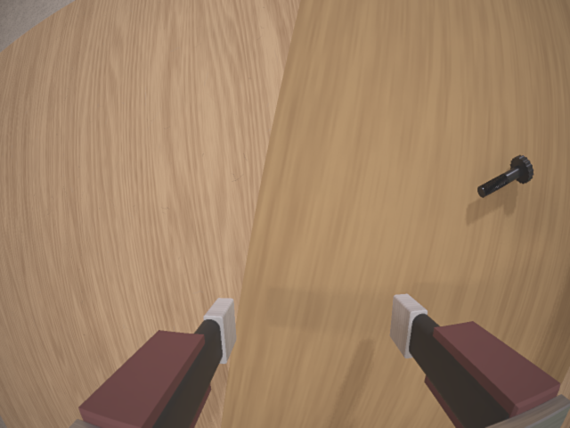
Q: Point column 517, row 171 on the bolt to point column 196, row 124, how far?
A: Straight-line distance, point column 517, row 171 on the bolt to point column 196, row 124: 211 millimeters.
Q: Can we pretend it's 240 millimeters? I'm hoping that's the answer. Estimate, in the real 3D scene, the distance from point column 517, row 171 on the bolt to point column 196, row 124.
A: The 3D distance between point column 517, row 171 on the bolt and point column 196, row 124 comes to 211 millimeters.
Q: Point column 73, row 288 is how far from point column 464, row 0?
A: The vector from point column 464, row 0 to point column 73, row 288 has a length of 386 millimeters.
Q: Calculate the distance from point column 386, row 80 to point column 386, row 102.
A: The straight-line distance between point column 386, row 80 and point column 386, row 102 is 15 millimeters.
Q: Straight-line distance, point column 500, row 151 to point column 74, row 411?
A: Point column 500, row 151 and point column 74, row 411 are 442 millimeters apart.
